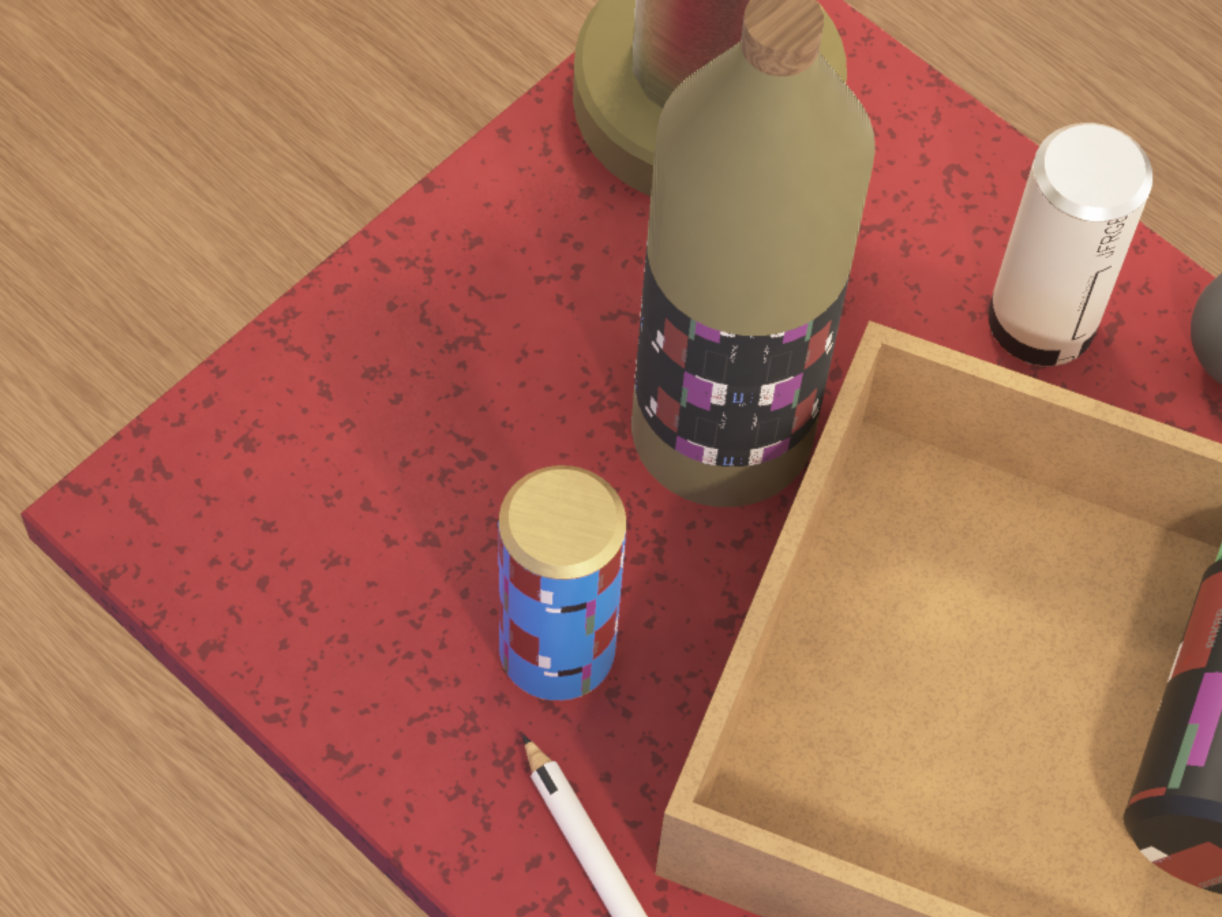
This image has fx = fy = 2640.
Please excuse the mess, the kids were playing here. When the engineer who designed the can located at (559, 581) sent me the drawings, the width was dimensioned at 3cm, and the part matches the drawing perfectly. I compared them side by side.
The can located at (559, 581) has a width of 3cm.
